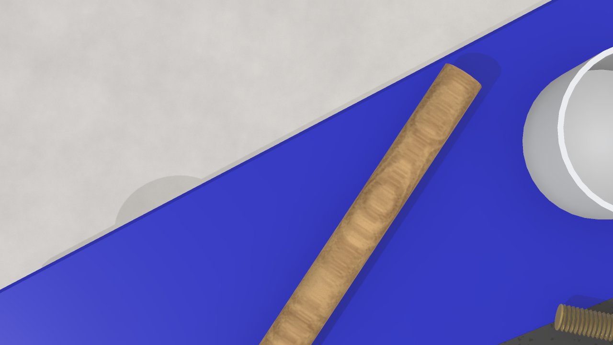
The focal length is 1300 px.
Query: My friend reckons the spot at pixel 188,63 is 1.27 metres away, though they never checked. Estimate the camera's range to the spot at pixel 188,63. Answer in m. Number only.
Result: 1.399
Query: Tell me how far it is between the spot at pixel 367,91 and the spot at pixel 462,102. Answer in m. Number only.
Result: 0.661
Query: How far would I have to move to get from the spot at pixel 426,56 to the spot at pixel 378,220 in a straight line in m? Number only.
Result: 0.688
